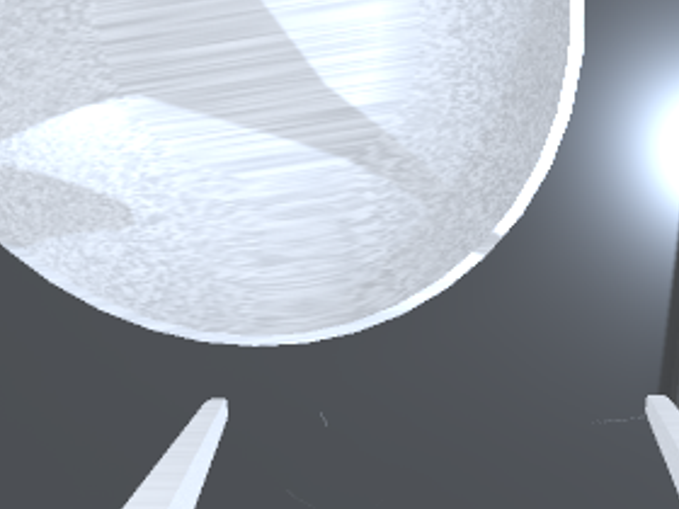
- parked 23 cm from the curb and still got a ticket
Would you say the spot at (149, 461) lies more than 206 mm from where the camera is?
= Yes
